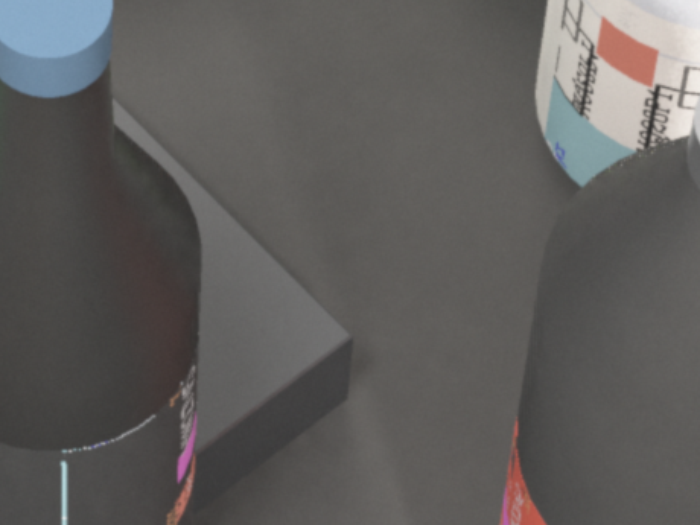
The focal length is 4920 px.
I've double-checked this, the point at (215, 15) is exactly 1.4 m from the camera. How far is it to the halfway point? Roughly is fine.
0.7 m
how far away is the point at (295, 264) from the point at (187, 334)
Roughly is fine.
0.2 m
